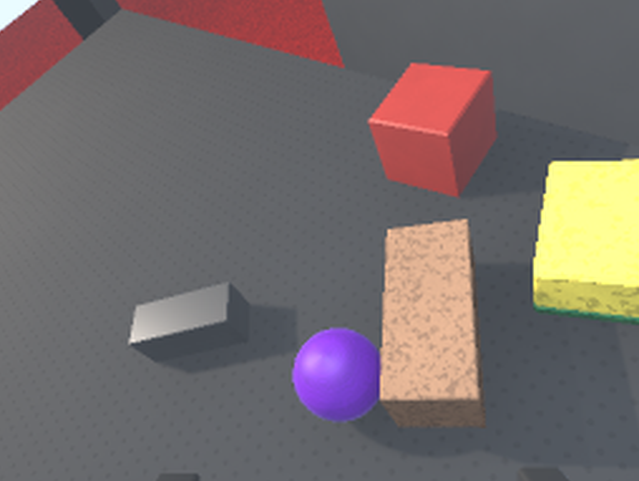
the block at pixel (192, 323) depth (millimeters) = 266
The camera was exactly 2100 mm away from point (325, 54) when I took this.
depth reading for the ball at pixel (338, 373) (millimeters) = 207
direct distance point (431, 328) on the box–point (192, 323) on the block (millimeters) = 136
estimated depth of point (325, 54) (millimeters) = 2100
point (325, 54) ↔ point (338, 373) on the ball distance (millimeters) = 2060
